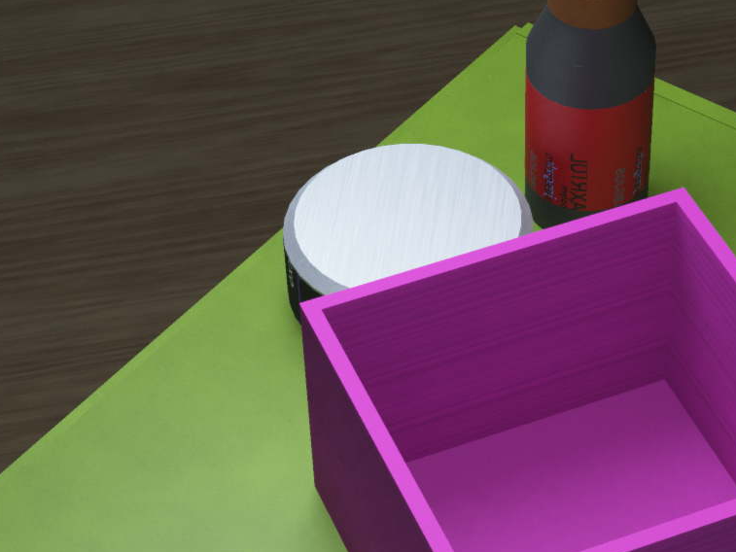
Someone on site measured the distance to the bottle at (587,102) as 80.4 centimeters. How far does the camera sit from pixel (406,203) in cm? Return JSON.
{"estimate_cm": 81.4}
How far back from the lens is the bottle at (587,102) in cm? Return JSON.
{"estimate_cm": 80.4}
